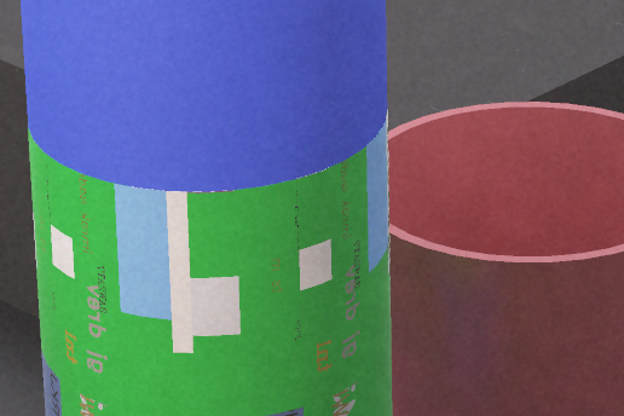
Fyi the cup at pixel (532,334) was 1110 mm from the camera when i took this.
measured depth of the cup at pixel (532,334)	1110 mm.
